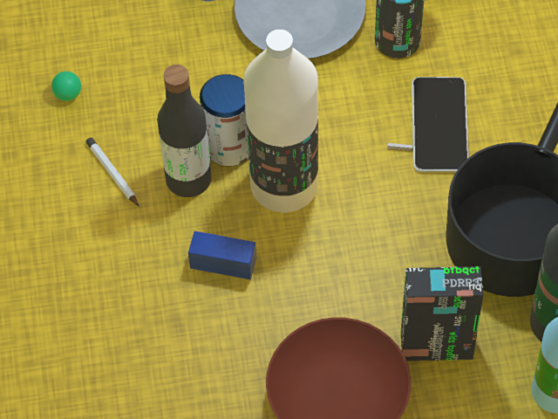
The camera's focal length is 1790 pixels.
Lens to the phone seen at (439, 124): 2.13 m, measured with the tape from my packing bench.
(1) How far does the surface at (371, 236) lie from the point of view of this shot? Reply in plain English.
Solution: 2.06 m from the camera.
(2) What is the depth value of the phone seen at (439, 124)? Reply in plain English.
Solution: It's 2.13 m.
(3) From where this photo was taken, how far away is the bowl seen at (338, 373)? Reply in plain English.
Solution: 1.97 m.
